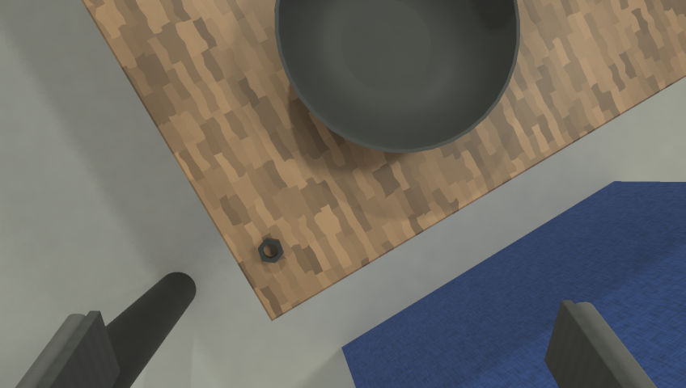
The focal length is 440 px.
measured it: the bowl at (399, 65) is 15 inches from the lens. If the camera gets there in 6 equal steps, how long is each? Going by the figure you gave, it's 2.5 inches.
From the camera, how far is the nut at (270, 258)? The depth is 14.4 inches.
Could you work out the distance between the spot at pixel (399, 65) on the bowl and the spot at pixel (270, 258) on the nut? I get 7.8 inches.
